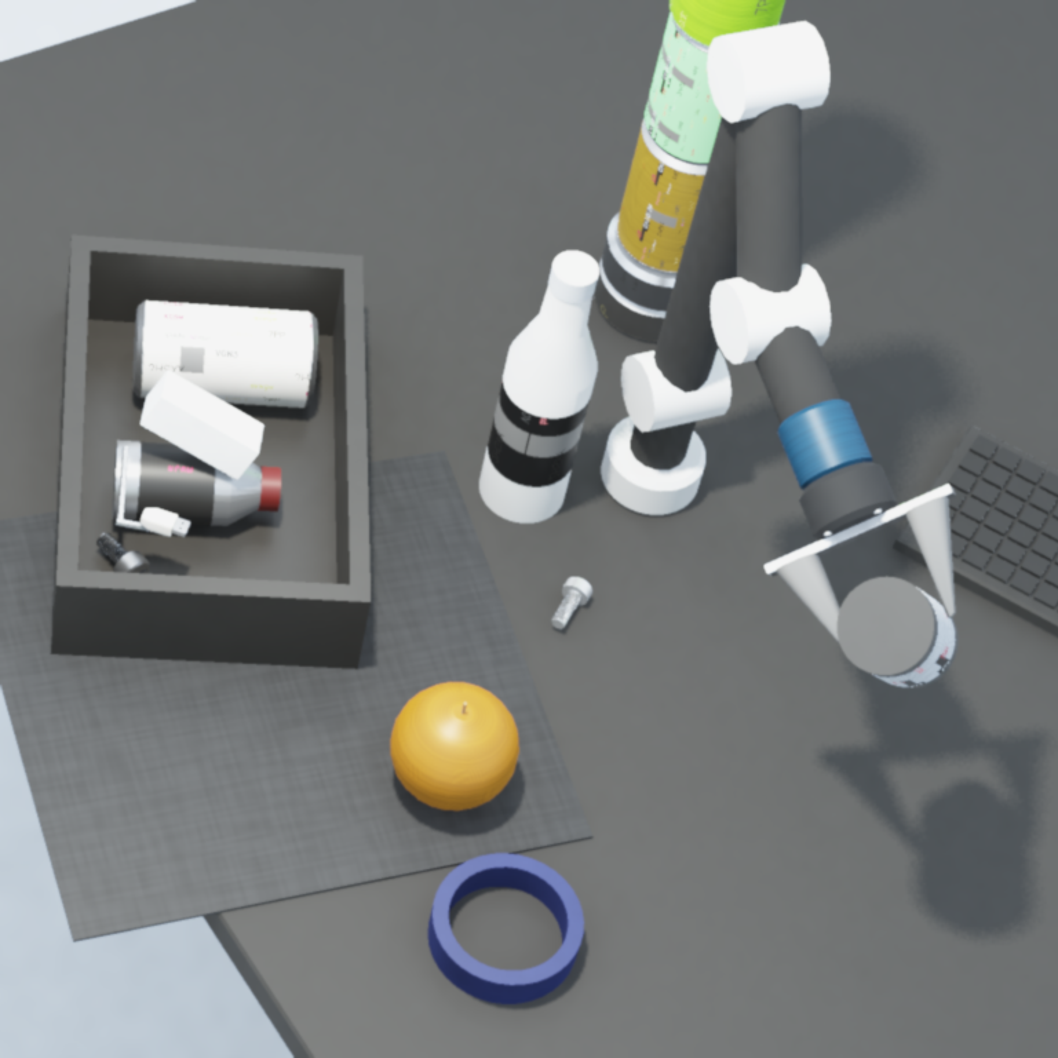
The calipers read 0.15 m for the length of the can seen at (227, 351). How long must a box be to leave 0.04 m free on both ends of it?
0.23 m
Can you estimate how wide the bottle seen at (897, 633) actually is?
Approximately 0.07 m
